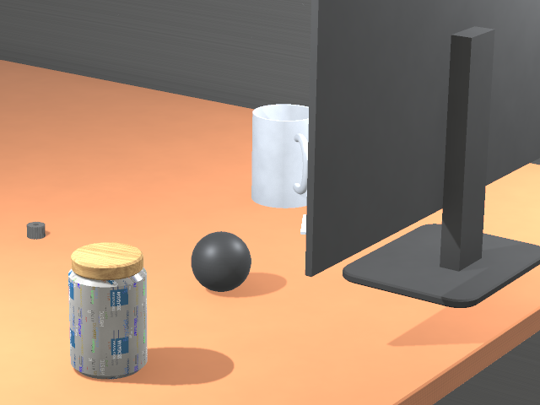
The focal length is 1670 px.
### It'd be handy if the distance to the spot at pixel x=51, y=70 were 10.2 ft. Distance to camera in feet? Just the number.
9.2

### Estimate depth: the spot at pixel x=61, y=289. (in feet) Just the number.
6.1

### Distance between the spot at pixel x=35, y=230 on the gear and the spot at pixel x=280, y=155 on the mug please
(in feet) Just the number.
1.1

